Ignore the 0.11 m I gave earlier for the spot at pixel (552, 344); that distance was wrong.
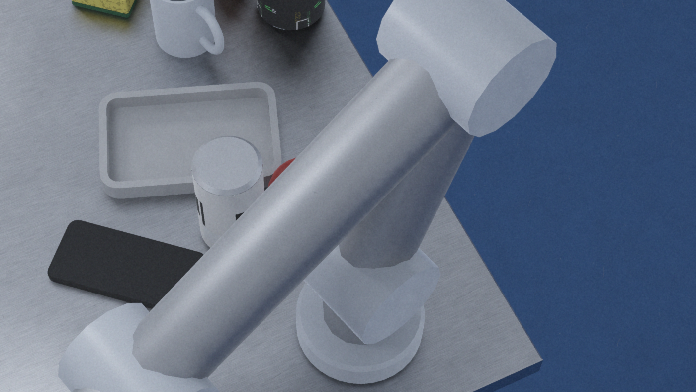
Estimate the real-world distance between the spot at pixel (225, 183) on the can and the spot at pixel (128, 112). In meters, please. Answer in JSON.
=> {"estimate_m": 0.23}
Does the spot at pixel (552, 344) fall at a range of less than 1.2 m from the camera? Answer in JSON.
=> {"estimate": false}
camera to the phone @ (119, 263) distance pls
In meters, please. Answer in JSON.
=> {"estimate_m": 1.3}
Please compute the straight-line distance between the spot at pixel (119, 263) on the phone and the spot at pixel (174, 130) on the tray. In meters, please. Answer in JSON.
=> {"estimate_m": 0.17}
